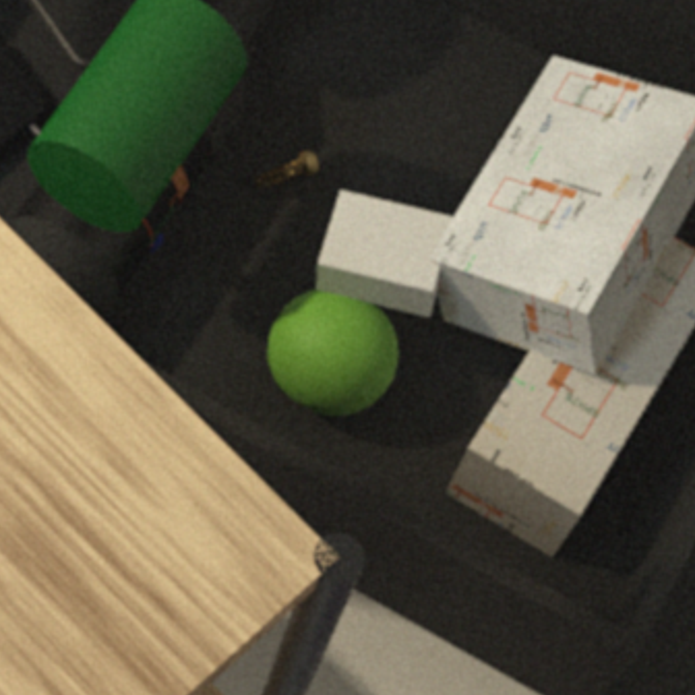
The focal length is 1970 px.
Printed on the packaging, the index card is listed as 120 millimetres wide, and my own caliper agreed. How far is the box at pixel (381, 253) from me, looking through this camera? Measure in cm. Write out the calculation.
Real span ~ 6.7 cm
Edge pixels: (324, 238), (439, 266)
Span in pixels = sqrt((439 - 324)**2 + (266 - 238)**2) = 118 px
Distance = focal length * real span / span in pixels = 1970 * 6.7 / 118 = 111.9 cm
